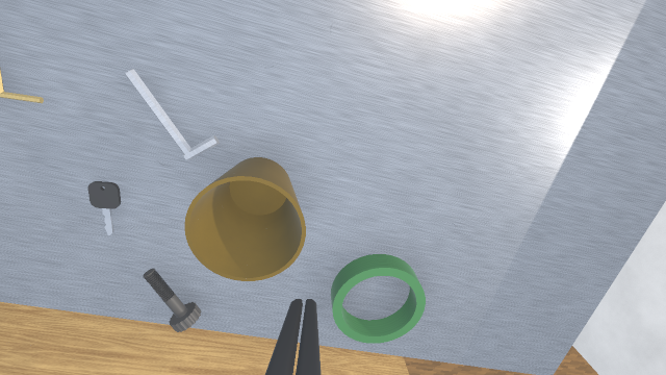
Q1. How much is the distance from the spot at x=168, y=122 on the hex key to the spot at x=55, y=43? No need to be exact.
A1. 0.1 m.

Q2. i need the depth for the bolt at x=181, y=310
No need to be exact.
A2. 0.34 m.

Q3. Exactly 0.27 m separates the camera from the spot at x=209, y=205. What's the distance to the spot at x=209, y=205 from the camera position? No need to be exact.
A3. 0.27 m.

